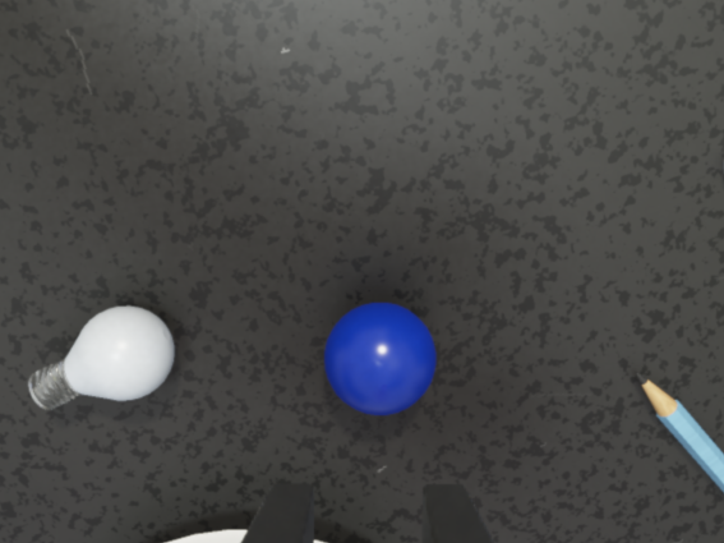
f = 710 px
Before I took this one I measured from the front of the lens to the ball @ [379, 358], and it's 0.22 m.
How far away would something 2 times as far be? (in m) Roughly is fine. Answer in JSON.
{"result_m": 0.44}

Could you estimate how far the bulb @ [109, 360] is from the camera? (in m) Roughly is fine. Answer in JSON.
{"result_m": 0.22}

